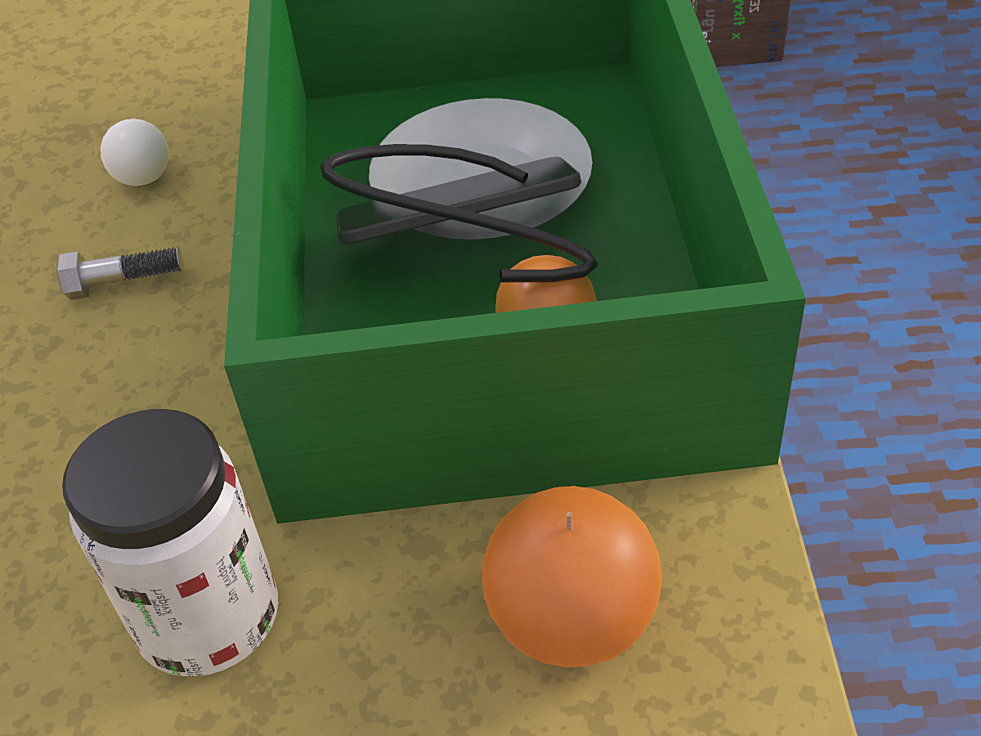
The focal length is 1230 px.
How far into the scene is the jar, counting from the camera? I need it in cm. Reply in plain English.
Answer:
It's 50.2 cm away.
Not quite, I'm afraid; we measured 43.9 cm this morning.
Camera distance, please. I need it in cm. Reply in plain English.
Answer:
The camera is 43.9 cm from the jar.
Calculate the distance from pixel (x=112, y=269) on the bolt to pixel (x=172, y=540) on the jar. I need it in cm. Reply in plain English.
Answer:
Straight line: 25.8 cm.
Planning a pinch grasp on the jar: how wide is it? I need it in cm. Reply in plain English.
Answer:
5.9 cm wide.
